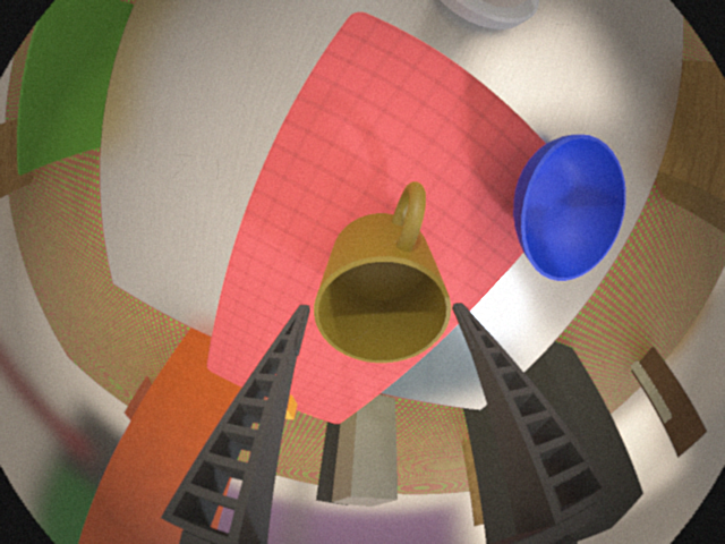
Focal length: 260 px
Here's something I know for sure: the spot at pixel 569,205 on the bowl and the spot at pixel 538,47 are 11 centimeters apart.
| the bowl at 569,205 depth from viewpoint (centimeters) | 13 |
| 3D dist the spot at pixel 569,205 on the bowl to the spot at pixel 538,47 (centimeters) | 11 |
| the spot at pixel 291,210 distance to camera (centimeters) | 15 |
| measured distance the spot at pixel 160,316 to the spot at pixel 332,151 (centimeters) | 129 |
